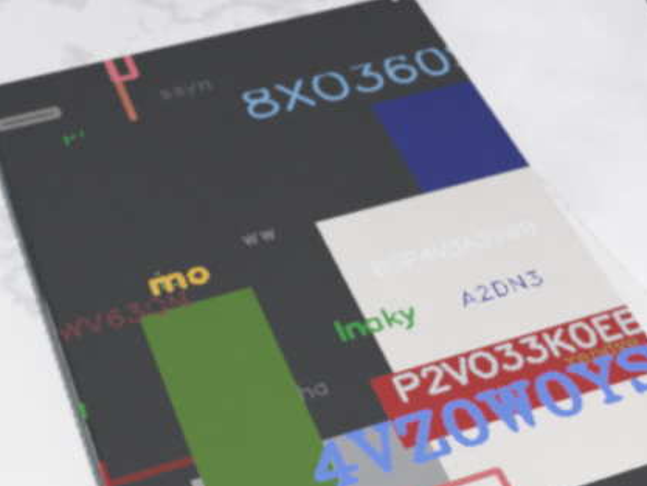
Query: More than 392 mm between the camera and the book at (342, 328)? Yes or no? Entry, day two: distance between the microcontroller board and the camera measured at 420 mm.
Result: no
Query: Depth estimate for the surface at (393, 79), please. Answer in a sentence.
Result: The depth is 391 mm.
